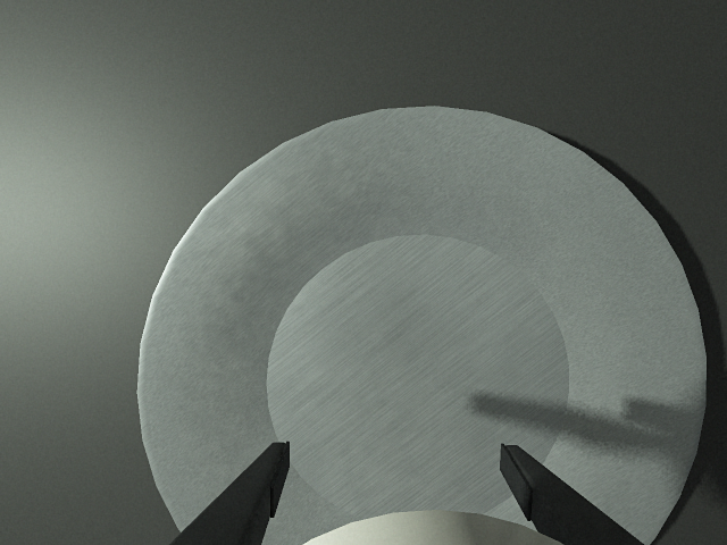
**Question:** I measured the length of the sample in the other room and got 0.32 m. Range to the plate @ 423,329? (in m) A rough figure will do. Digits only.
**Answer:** 0.21

